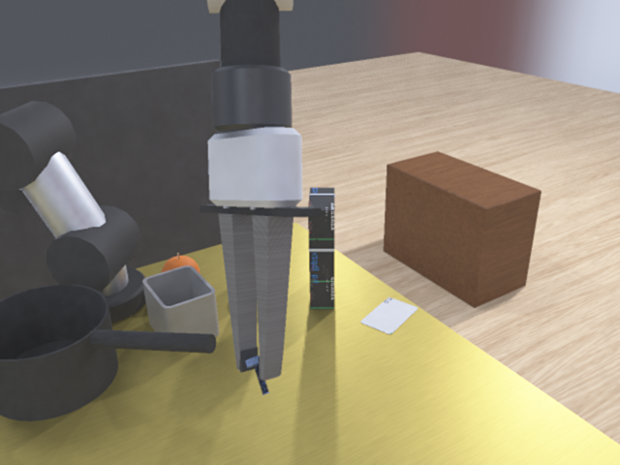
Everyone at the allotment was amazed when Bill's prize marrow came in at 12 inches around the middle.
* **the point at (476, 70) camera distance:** 232 inches
